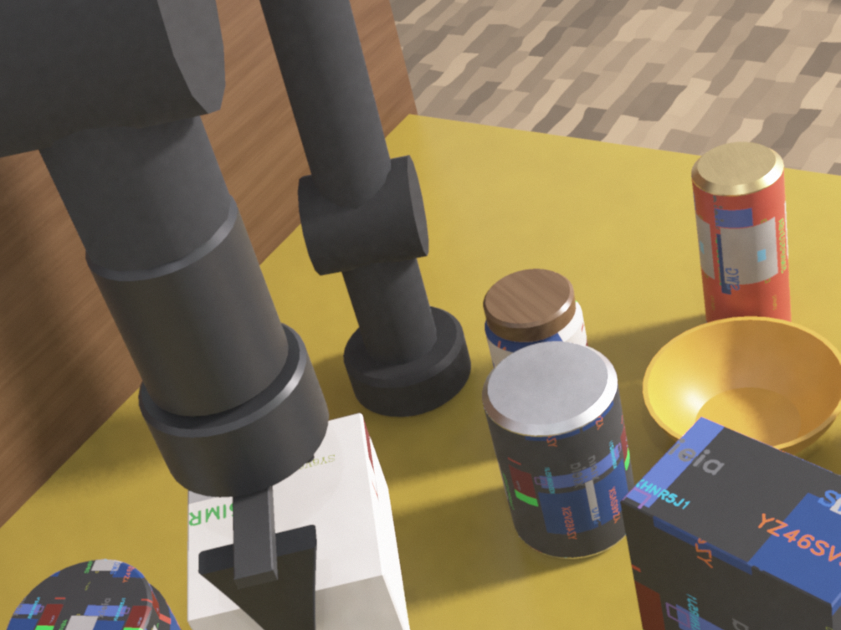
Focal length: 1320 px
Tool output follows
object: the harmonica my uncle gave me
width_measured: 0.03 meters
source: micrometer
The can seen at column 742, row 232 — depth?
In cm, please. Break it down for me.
Real span ~ 10.9 cm
Edge pixels: (736, 143), (744, 316)
Apparent span = sqrt((744 - 736)**2 + (316 - 143)**2) = 173 px
Depth = focal length * real span / apparent span = 1320 * 10.9 / 173 = 83.2 cm
